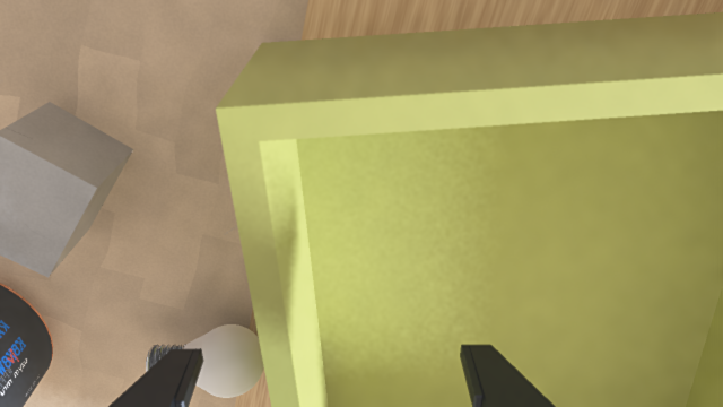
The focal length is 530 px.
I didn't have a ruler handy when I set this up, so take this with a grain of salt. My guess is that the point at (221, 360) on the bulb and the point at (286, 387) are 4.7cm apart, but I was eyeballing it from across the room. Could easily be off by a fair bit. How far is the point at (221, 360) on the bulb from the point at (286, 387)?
roughly 6.7cm

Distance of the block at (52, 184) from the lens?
Roughly 15.8cm.

